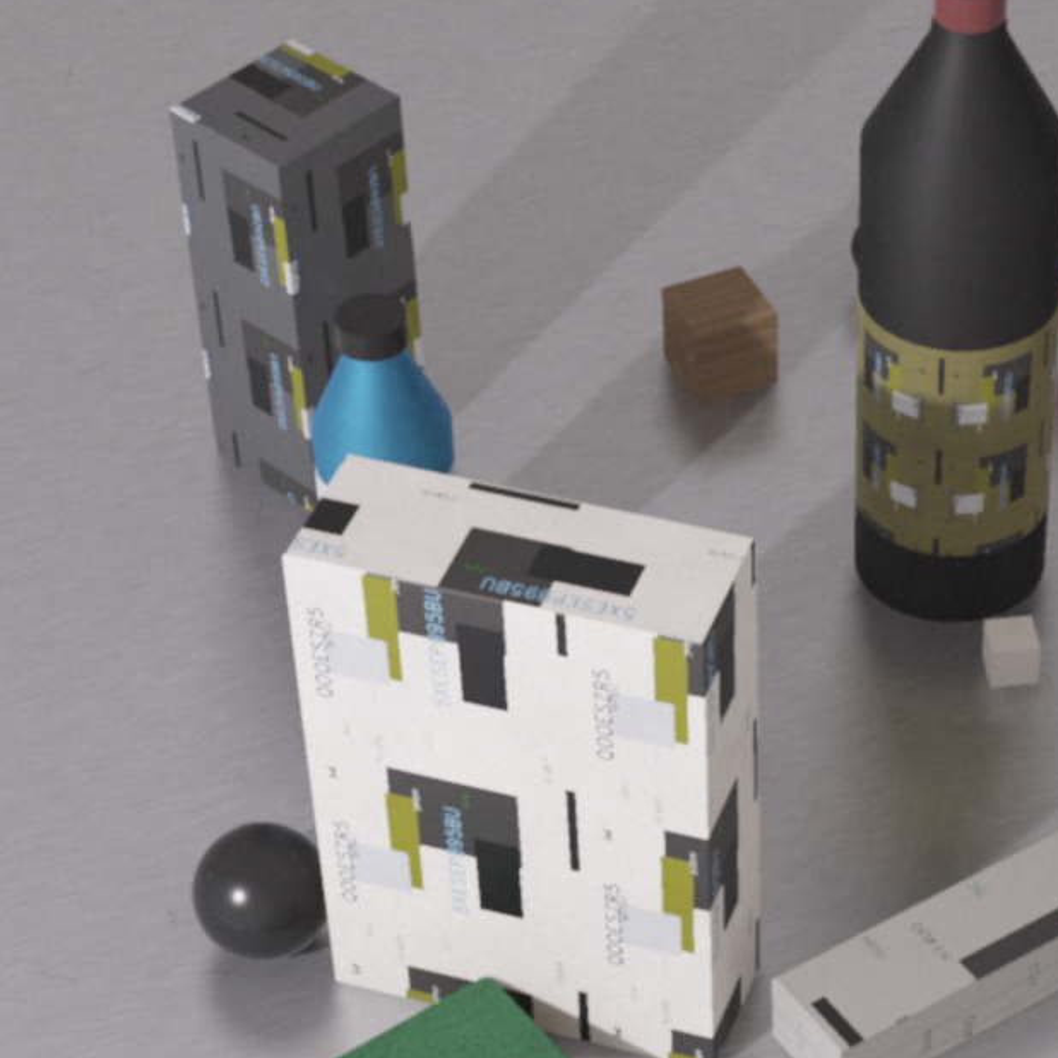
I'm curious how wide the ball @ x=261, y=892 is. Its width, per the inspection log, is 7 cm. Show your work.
True size = 7.0 cm (as stated)
There's nothing to calculate: the width is 7.0 cm.
